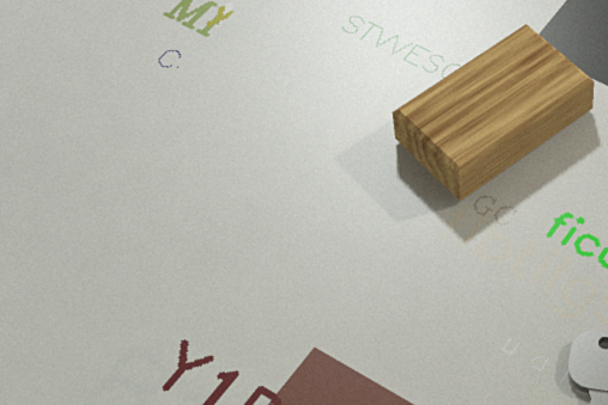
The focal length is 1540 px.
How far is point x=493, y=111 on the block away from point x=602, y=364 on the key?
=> Just about 85 millimetres.
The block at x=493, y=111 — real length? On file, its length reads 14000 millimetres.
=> That 14000 millimetres doesn't fit this picture. I'd estimate 55 millimetres.
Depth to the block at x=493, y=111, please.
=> Looks like 459 millimetres.
